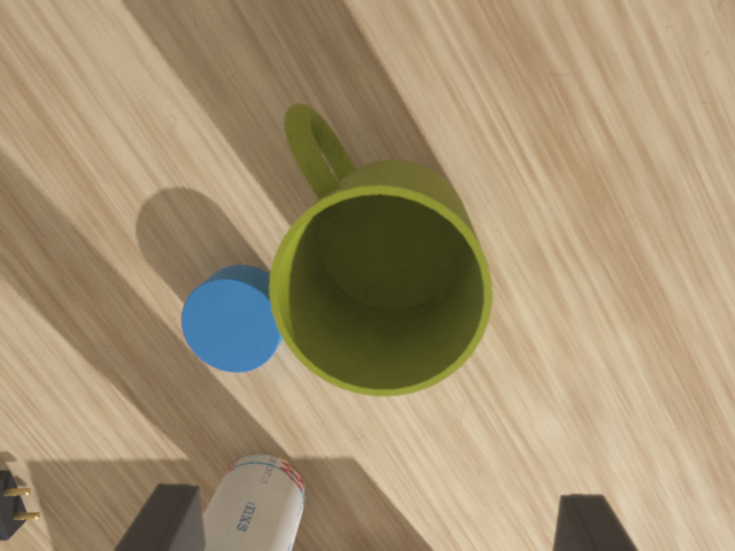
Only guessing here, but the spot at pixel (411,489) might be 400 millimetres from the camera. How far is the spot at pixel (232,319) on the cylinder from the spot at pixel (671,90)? 241 millimetres
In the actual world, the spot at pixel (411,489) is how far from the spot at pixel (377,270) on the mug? 144 millimetres
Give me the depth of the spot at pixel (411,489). 333 millimetres
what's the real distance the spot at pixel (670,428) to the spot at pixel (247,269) 253 millimetres
